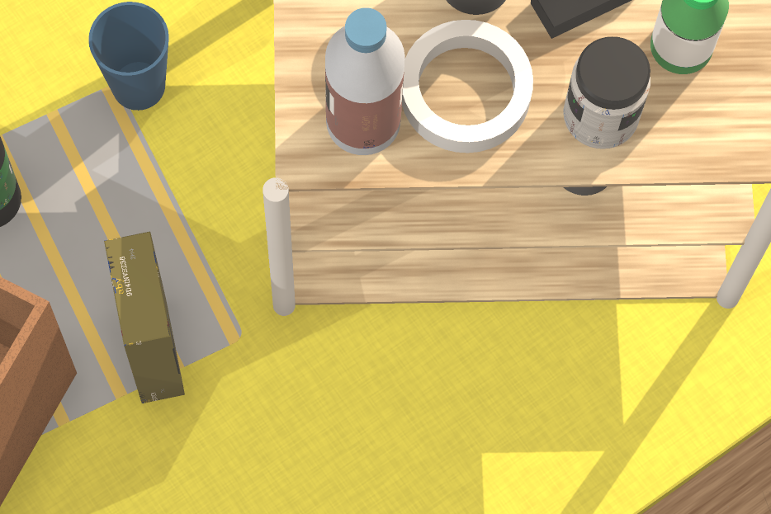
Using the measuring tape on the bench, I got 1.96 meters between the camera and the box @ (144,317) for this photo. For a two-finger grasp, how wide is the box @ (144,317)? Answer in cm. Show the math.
Depth = 196.0 cm, as given
Edges: (120, 322), (168, 313)
Size in the image = √((168 − 120)² + (322 − 313)²) = 49 px
Focal length ≈ 2380 px
True size = depth × size in the image / focal length = 196.0 × 49 / 2380 = 4.0 cm
